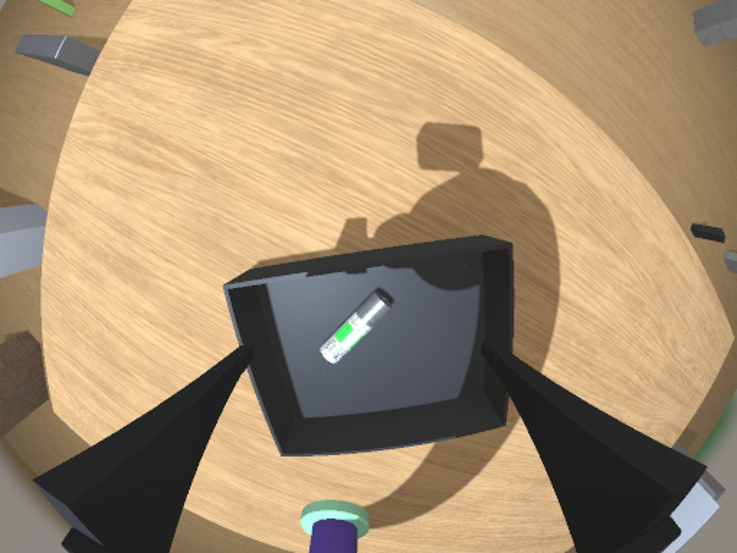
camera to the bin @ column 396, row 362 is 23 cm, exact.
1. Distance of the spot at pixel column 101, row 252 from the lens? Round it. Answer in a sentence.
Along the camera's viewing axis, the spot at pixel column 101, row 252 is 21 cm out.
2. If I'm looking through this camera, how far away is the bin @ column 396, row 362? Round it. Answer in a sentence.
Seen from the camera, the bin @ column 396, row 362 lies at a depth of 23 cm.
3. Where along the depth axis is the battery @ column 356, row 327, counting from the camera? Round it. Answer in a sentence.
The battery @ column 356, row 327 has a depth from the camera of 21 cm.
